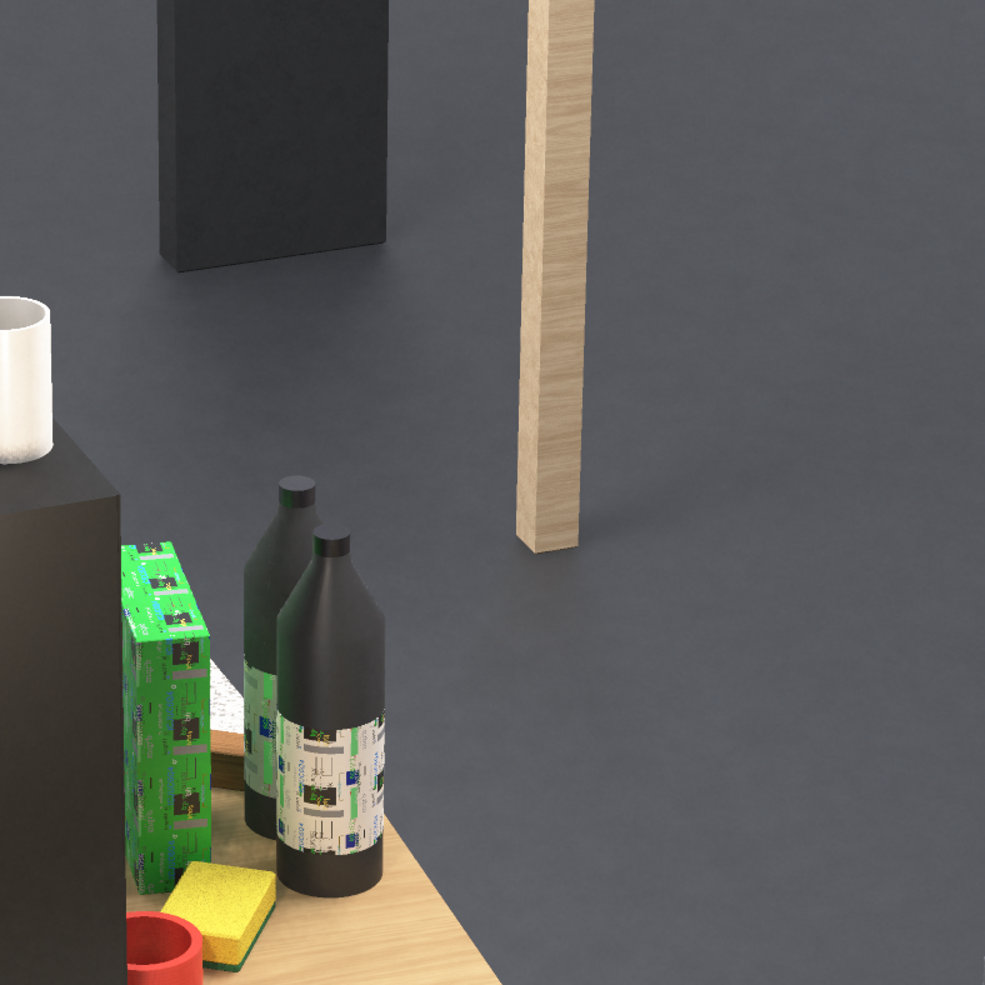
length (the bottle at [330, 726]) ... 0.32 m.
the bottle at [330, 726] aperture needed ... 0.09 m.
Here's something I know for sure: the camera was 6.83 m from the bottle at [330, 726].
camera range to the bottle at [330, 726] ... 6.83 m.
